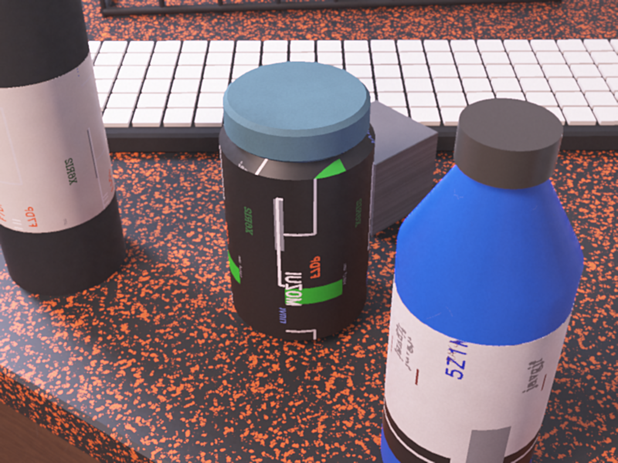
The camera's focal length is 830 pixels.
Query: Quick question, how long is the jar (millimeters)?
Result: 123 millimeters
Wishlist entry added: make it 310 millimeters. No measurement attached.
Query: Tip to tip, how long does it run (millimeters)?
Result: 123 millimeters
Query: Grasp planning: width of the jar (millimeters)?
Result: 62 millimeters
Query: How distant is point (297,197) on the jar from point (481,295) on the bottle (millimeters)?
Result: 102 millimeters
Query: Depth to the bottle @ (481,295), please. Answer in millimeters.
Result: 248 millimeters
